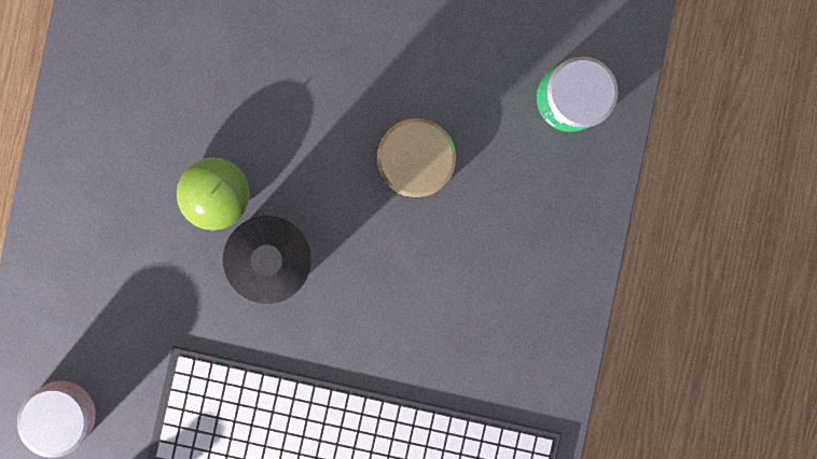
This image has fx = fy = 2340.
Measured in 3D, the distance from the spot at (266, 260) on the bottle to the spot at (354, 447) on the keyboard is 1.2 feet.
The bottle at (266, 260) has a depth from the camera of 7.4 feet.
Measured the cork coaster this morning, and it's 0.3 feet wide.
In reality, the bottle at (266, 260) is 0.3 feet wide.
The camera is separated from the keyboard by 8.3 feet.
